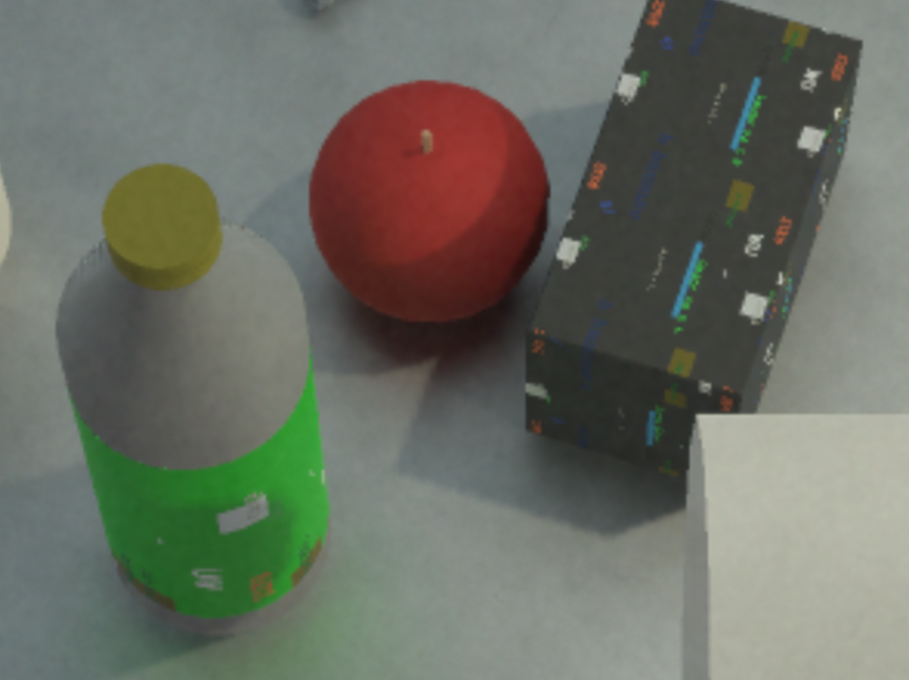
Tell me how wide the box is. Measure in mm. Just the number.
71
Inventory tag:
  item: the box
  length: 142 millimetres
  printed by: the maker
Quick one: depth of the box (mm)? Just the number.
1160
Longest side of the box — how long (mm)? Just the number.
142
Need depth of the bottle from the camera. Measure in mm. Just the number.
1044
